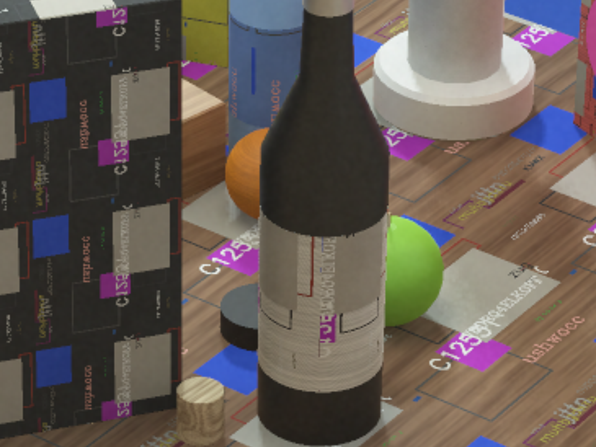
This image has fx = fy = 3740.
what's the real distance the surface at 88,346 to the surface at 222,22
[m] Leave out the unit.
0.44
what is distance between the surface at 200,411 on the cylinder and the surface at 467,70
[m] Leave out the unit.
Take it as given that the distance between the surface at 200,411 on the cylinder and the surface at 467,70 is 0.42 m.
0.42
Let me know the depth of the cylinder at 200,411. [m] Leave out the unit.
2.25
